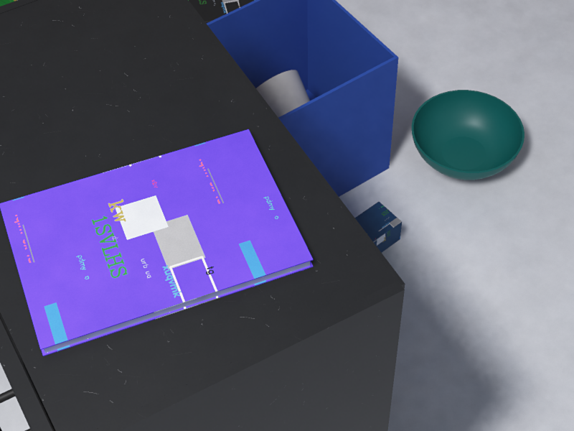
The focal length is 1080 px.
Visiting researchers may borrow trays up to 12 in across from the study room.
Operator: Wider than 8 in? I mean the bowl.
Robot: No
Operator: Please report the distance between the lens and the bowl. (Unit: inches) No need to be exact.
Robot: 63 in
